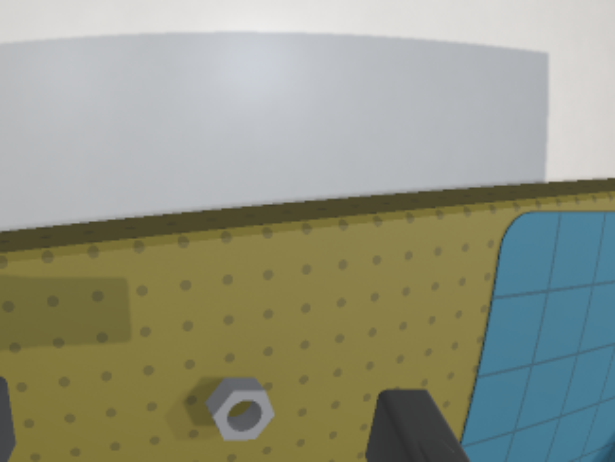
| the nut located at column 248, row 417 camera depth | 162 millimetres |
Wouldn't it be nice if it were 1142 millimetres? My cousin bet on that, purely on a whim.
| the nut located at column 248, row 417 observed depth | 162 millimetres |
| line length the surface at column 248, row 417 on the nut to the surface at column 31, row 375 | 63 millimetres |
